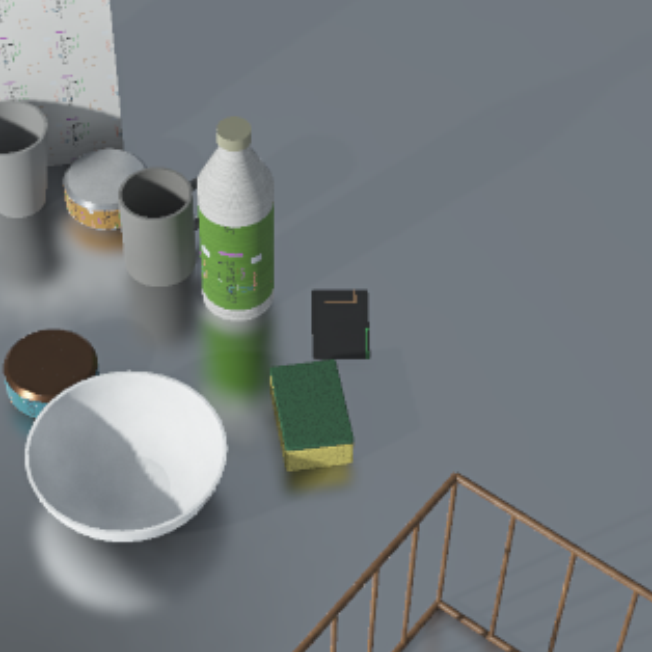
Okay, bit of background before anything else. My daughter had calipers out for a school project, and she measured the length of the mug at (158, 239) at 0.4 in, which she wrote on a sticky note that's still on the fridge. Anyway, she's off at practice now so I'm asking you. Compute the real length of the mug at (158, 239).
I think there's been a mix-up: it looks like 0.4 ft, not 0.4 in.

